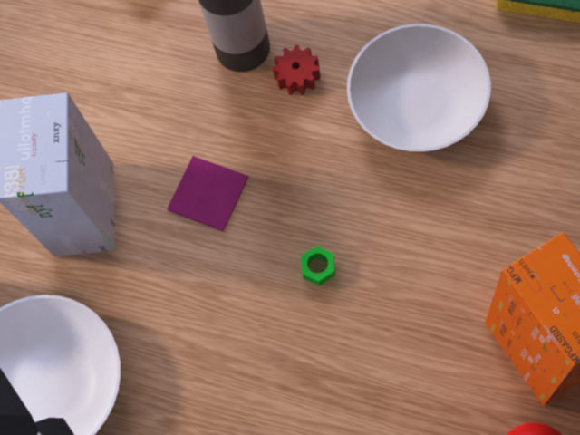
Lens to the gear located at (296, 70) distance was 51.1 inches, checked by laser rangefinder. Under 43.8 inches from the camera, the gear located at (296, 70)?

No.

